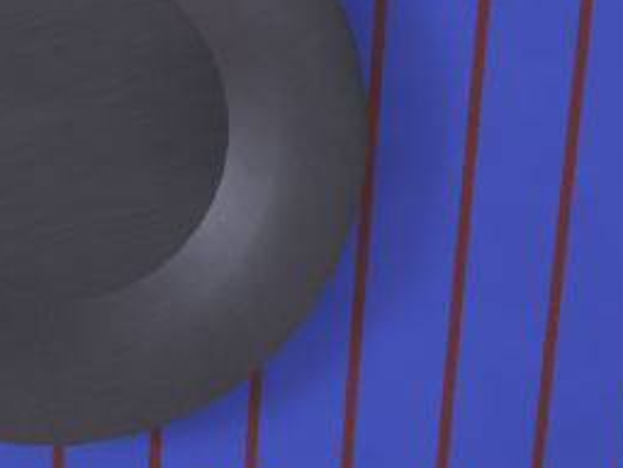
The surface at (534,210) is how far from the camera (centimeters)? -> 36.9
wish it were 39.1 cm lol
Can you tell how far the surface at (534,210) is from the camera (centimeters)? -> 36.9
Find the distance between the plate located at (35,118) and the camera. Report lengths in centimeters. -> 35.2
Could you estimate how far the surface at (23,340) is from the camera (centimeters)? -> 36.5
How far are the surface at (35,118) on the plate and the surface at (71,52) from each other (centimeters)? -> 2.6
